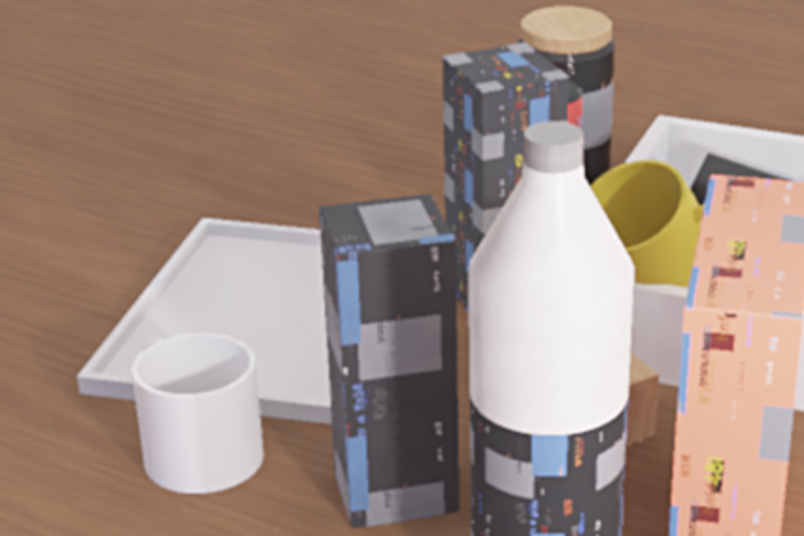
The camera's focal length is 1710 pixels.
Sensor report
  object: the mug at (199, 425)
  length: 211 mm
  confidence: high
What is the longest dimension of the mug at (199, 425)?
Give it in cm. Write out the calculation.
Physical size = 21.1 cm (given)
No estimate is needed, so the answer is 21.1 cm.
